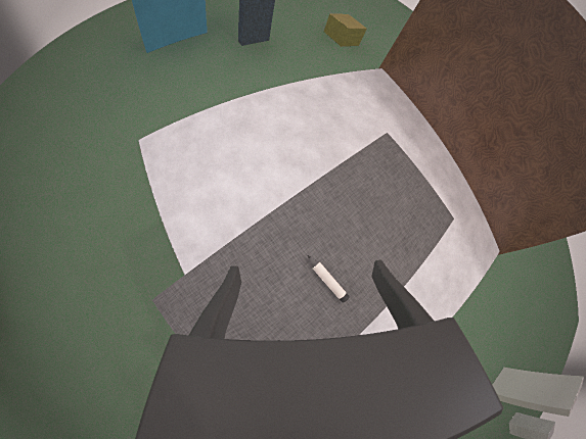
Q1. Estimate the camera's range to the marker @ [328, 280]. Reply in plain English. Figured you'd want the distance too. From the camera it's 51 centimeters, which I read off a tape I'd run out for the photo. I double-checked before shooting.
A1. 51 centimeters from the camera.

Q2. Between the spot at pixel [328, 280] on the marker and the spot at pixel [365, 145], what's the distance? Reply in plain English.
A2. I get 42 centimeters.

